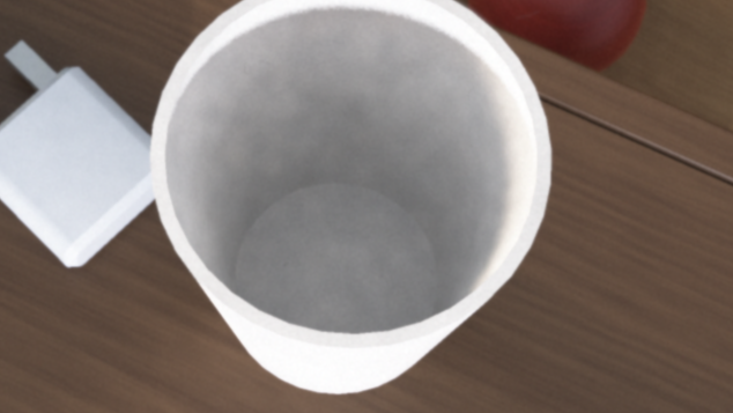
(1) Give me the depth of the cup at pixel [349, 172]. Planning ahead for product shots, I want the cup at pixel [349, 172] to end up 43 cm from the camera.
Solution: 46.1 cm
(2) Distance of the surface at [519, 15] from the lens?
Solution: 71 cm
